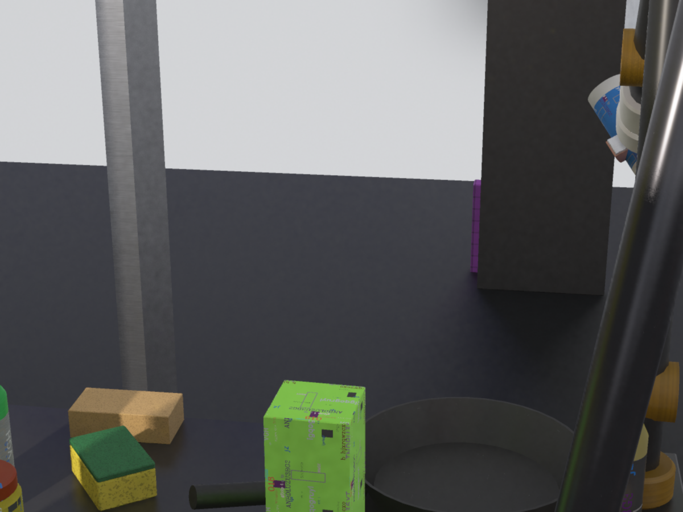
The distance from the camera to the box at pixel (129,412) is 130 centimetres.
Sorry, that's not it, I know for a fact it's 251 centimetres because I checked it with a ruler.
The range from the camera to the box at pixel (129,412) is 251 centimetres.
